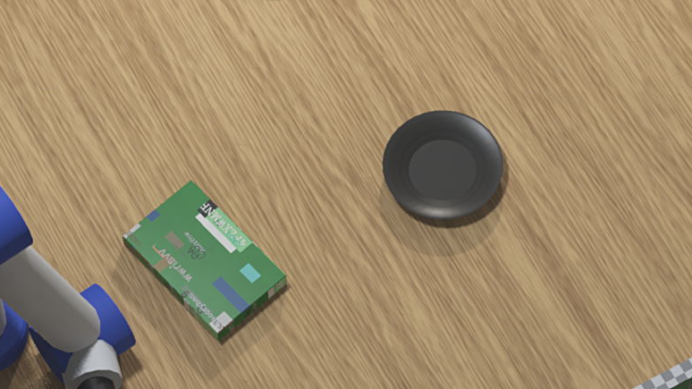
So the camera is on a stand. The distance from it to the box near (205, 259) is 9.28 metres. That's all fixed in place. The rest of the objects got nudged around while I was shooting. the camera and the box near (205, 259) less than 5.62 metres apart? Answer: Nope.
